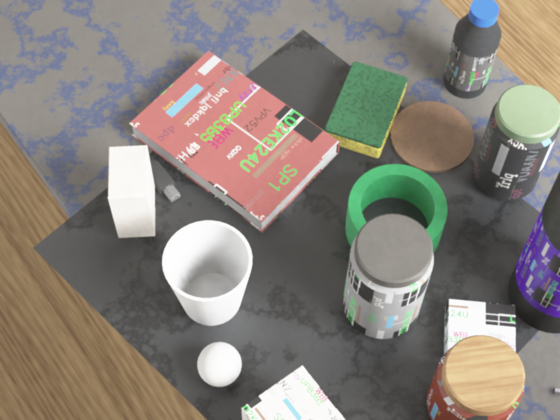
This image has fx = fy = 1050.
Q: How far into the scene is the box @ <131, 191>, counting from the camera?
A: I'd say 41in.
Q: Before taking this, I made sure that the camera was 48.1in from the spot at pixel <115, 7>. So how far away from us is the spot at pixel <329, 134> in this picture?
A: Depth: 43.8in.
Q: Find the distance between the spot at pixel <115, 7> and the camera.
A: It's 48.1in away.
